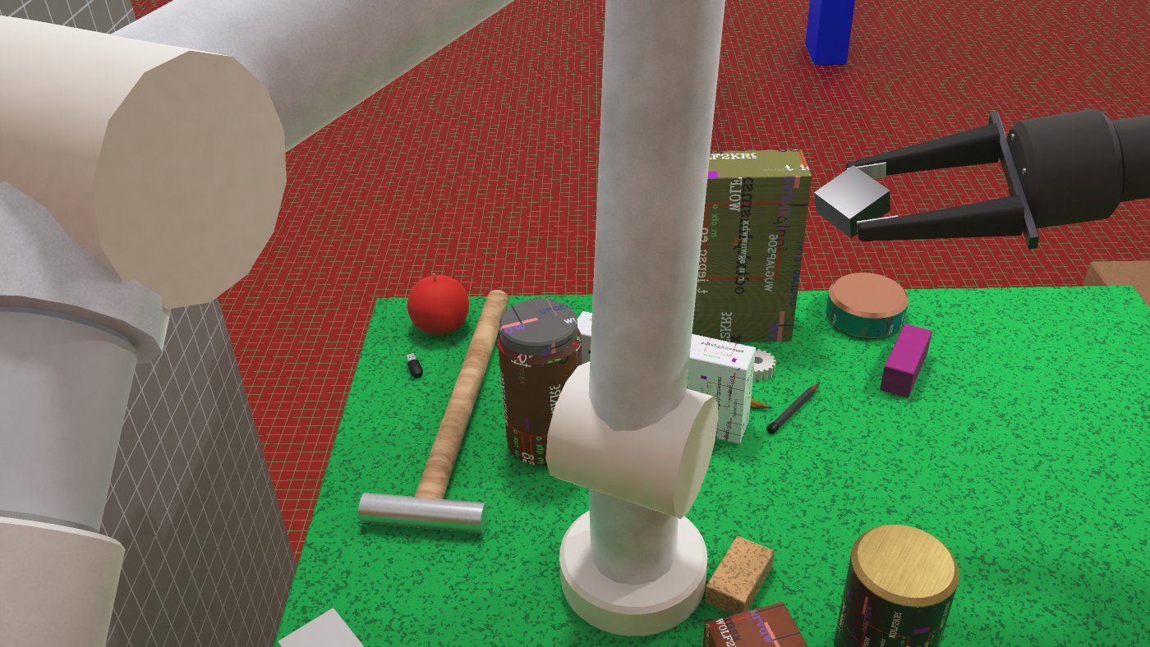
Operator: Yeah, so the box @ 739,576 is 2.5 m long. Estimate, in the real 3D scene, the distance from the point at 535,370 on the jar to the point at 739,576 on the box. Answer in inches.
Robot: Somewhere around 9.5 inches.
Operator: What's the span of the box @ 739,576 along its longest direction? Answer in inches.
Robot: Roughly 2.5 inches. The 2.5 m figure must have the wrong number or unit.
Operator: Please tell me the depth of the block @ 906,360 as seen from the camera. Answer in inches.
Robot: Close to 40.1 inches.
